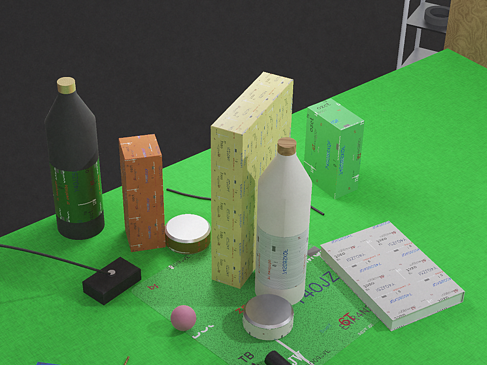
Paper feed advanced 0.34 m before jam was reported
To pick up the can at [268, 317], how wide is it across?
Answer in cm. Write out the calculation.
Depth: about 167.6 cm
Endpoints: (243, 317), (293, 317)
Apparent size = 293 - 243 = 50 px
Focal length: about 1010 px
True size = depth * apparent size / focal length = 167.6 * 50 / 1010 = 8.3 cm
